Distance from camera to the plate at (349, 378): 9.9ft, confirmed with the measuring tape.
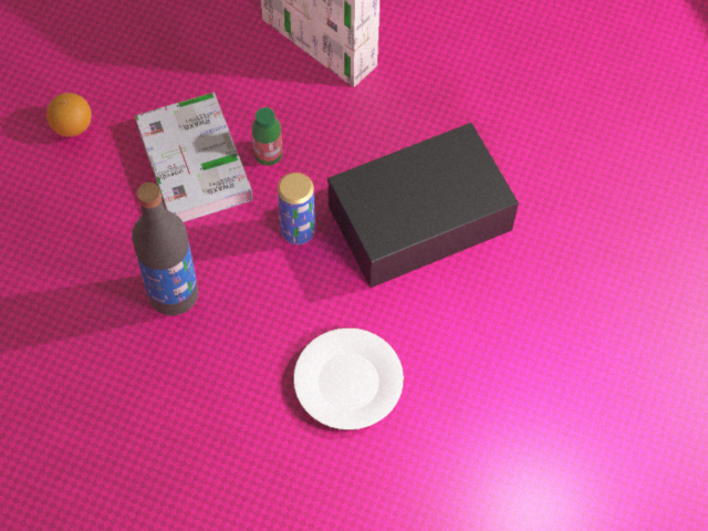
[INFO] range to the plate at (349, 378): 9.9ft
